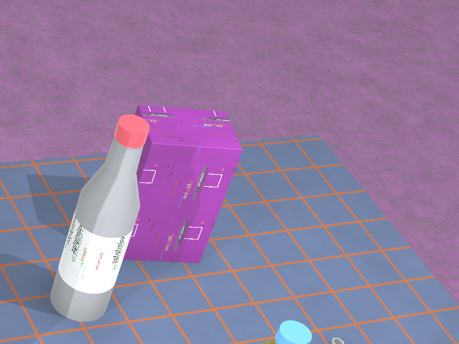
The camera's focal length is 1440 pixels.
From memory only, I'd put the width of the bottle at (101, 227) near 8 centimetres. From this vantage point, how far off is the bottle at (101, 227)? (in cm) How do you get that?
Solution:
Actual size ≈ 5.9 cm
Endpoints: (75, 208), (133, 226)
Size in the image = sqrt((133 - 75)^2 + (226 - 208)^2) = 61 px
Depth = focal length * actual size / size in the image = 1440 * 5.9 / 61 = 139.3 cm
